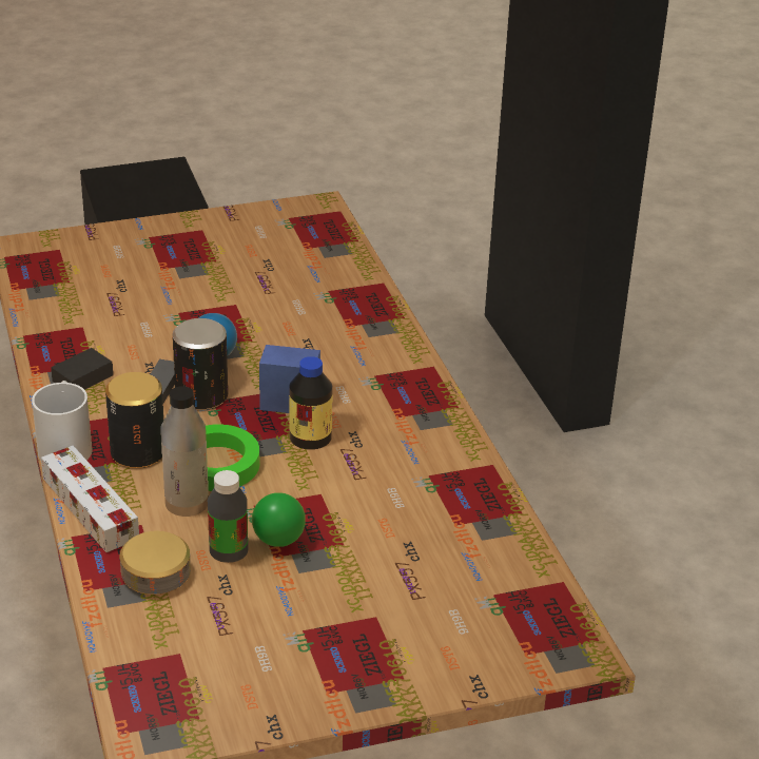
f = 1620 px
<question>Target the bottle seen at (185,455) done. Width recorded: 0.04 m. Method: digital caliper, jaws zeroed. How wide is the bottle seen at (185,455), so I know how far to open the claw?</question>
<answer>0.04 m</answer>
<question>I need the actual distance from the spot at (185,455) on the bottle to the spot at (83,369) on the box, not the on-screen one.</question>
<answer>Approximately 0.25 m</answer>
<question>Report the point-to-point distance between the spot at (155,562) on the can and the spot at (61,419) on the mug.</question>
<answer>Approximately 0.2 m</answer>
